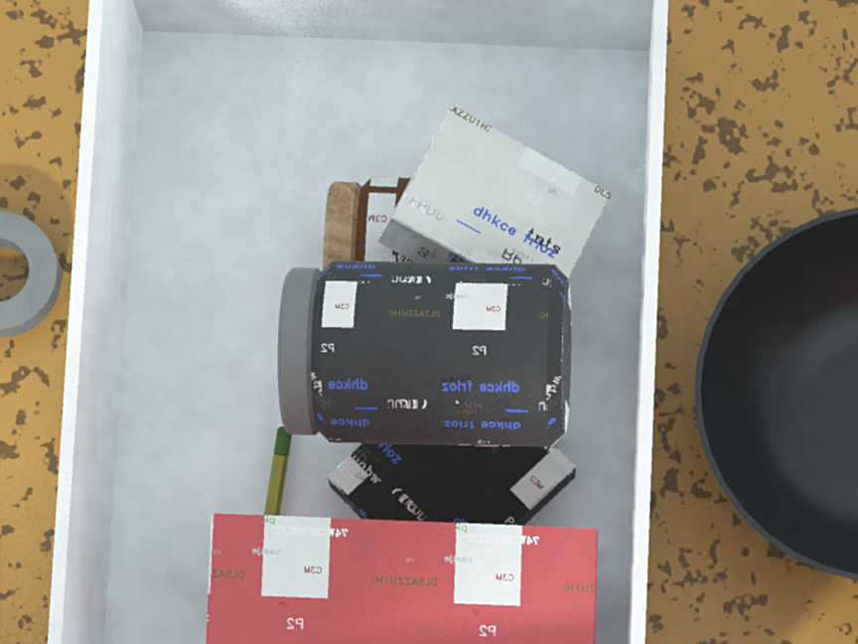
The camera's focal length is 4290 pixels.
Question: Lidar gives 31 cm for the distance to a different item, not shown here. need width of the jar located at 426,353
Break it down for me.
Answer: Distance: about 191.1 cm
Opposite edges: (422, 443), (425, 262)
Apparent span = sqrt((425 - 422)^2 + (443 - 262)^2) = 181 px
Actual span = distance * apparent span / focal length = 191.1 * 181 / 4290 = 8.1 cm
